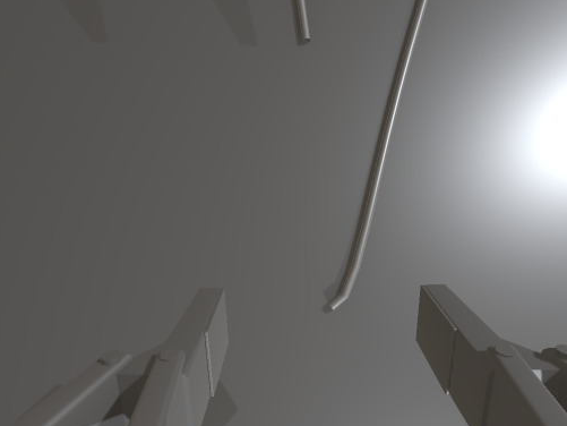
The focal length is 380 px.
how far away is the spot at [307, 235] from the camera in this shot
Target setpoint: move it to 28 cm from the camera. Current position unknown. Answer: 24.6 cm
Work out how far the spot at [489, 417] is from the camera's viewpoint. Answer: 9.3 cm
